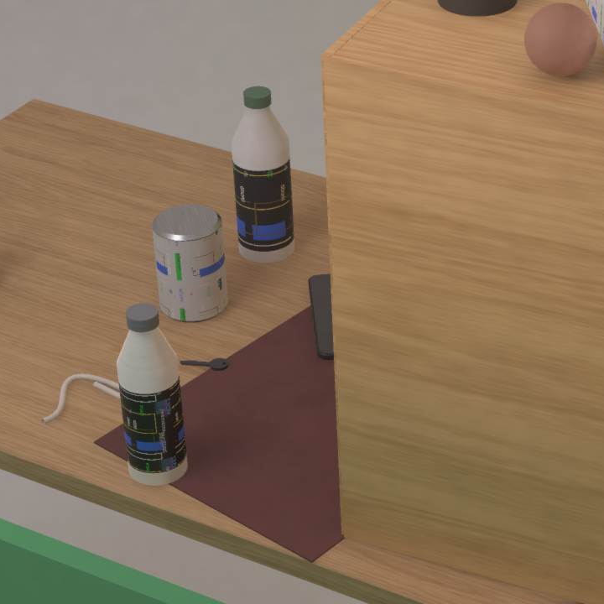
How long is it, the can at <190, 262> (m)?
Approx. 0.13 metres
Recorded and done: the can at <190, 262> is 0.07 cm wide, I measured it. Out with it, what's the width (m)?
I think there's been a mix-up: it looks like 0.07 metres, not 0.07 cm.
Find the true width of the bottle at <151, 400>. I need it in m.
Approx. 0.06 metres
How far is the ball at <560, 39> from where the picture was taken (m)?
Approx. 1.55 metres
